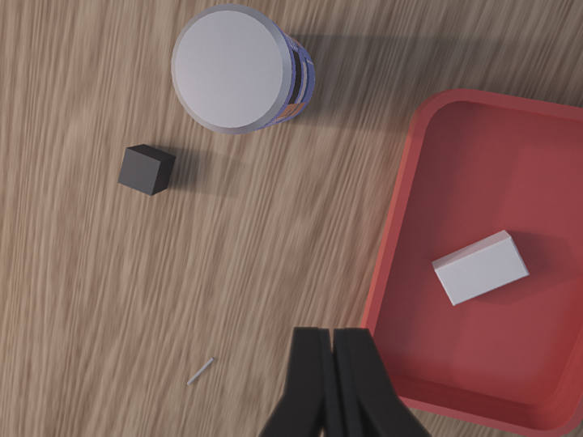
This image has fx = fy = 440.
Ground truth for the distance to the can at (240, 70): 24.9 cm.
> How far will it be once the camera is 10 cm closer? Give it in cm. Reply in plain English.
Going by the figure you gave, it's 14.9 cm.
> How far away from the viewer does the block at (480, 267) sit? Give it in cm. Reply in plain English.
It's 36.5 cm away.
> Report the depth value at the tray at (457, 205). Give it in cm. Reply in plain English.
The camera is 37.6 cm from the tray at (457, 205).
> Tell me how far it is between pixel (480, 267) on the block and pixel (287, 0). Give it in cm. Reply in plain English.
I get 26.9 cm.
